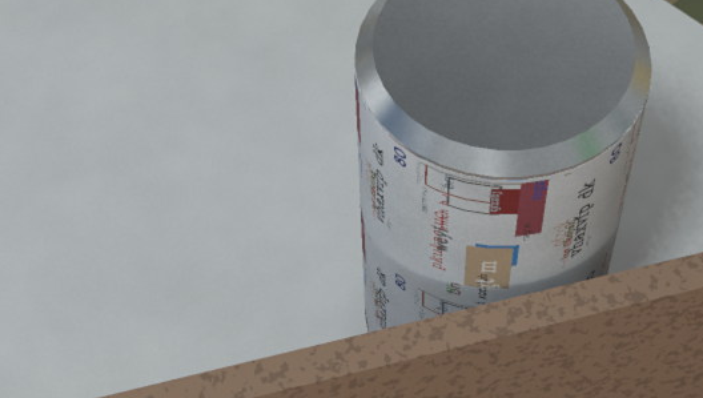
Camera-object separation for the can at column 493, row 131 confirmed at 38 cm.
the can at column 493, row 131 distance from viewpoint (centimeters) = 38
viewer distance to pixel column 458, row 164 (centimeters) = 37.9
